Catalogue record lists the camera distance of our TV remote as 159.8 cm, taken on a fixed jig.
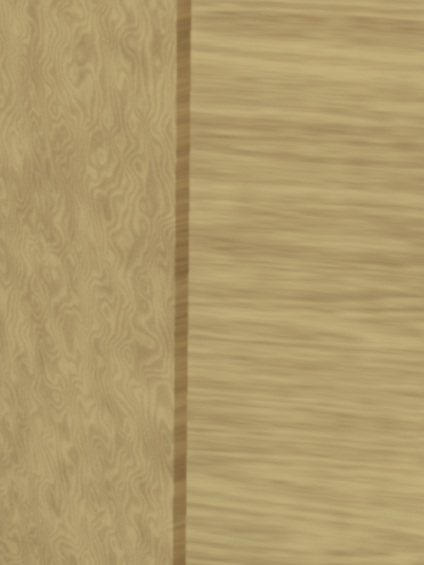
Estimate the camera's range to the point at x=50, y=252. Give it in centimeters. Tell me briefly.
The point at x=50, y=252 sits 94.6 cm from the camera.

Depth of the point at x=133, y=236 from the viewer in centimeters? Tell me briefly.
The point at x=133, y=236 is at a depth of 87.5 cm.

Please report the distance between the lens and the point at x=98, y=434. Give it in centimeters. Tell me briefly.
The camera depth at the point at x=98, y=434 is 94.1 cm.

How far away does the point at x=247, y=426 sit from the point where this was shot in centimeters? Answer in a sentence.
Along the camera's viewing axis, the point at x=247, y=426 is 86.1 cm out.

